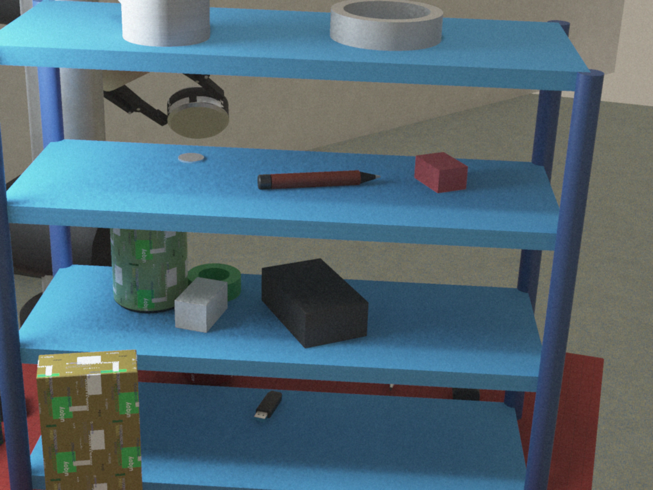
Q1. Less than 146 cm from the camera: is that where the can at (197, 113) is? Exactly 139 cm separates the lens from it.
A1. Yes.

